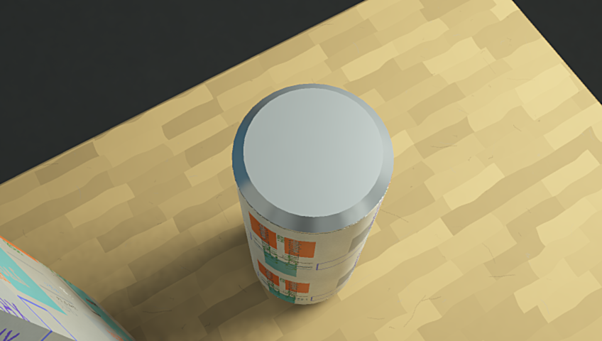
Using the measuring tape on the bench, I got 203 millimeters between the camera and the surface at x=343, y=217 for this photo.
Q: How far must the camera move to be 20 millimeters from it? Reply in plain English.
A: That comes to 183 millimeters.
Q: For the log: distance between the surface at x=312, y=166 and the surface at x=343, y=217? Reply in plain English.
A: 19 millimeters
